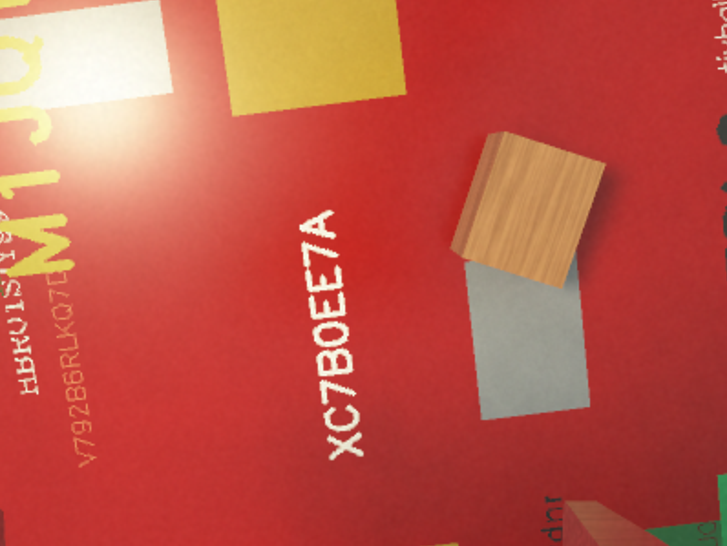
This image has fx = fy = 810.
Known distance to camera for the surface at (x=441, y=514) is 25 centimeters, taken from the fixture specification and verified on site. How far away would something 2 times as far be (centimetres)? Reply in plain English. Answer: Going by the figure you gave, it's 50 cm.
